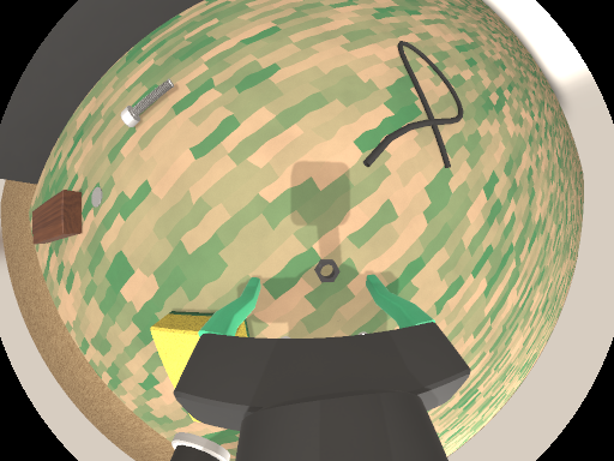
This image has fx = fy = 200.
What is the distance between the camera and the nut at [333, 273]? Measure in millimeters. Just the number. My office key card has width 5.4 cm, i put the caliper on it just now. 149
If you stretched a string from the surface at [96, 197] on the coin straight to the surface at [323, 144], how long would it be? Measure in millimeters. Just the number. 242
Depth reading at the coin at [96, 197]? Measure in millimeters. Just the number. 130
